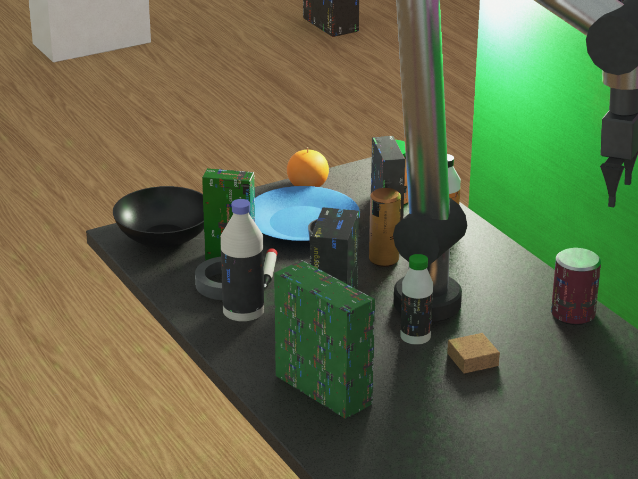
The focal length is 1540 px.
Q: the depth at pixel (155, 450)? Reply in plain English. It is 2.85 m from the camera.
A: The distance from the camera to pixel (155, 450) is 2.85 m.
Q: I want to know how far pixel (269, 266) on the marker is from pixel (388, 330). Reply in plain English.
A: Between pixel (269, 266) on the marker and pixel (388, 330), the distance is 0.22 m.
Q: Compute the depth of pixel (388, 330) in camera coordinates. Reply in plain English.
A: Pixel (388, 330) is at a depth of 2.05 m.
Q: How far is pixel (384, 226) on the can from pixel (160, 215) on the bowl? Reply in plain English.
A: Pixel (384, 226) on the can and pixel (160, 215) on the bowl are 0.36 m apart.
